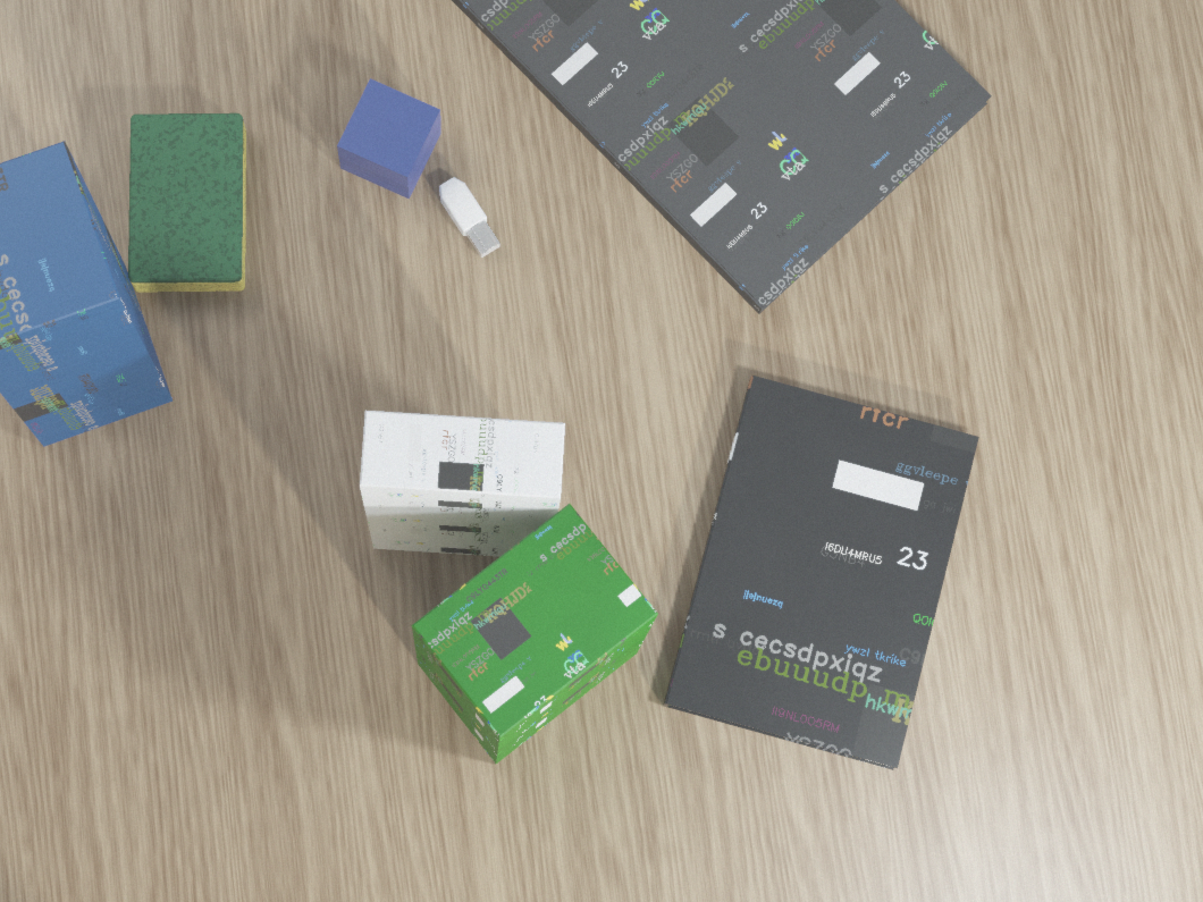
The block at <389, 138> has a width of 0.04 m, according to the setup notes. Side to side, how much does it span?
0.04 m
